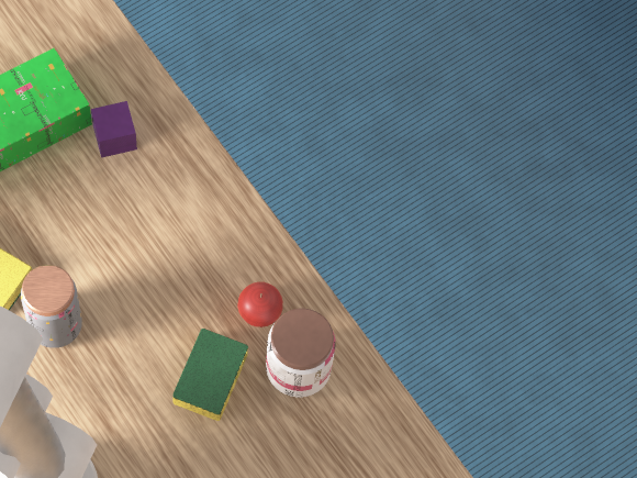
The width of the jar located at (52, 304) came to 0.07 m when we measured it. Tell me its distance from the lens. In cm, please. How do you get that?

Actual size = 7.0 cm (your figure)
Opposite edges: (24, 313), (77, 299)
Size in pixels = sqrt((77 - 24)**2 + (313 - 299)**2) = 55 px
Focal length ~ 1940 px
Depth = focal length * actual size / size in pixels = 1940 * 7.0 / 55 = 246.9 cm
